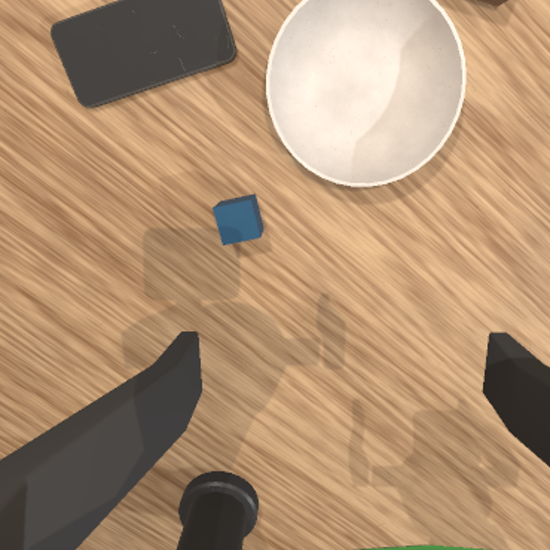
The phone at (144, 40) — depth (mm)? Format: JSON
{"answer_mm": 410}
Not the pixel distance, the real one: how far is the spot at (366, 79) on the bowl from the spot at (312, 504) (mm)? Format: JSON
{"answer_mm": 468}
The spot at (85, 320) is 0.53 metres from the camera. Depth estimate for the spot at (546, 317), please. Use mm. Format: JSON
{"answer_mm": 489}
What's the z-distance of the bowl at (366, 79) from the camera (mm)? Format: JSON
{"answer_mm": 426}
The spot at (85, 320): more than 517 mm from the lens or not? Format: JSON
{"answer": true}
